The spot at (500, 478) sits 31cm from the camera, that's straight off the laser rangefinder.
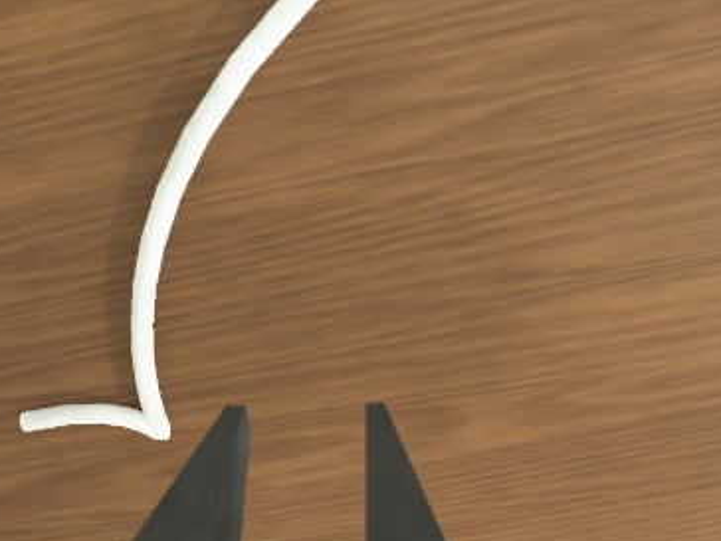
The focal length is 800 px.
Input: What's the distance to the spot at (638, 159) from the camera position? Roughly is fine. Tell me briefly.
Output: The depth is 22cm.
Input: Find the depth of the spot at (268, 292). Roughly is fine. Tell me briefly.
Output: 25cm from the camera.
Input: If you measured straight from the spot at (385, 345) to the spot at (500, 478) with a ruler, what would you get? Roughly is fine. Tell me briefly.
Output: 9cm
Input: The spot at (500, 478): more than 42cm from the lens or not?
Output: Nope.
